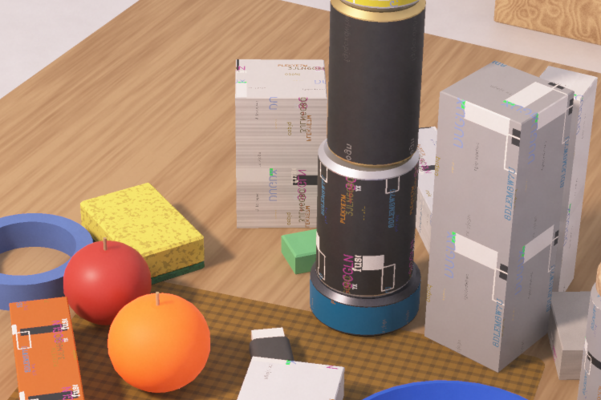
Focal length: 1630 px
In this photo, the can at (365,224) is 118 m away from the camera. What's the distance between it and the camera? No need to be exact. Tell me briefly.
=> It looks closer to 118 cm, so I'd double-check that 118 m.
